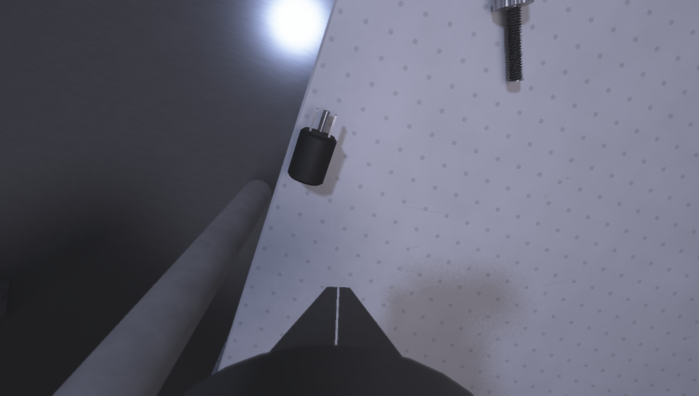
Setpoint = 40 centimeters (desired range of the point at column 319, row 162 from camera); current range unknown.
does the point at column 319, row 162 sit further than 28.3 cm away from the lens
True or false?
false

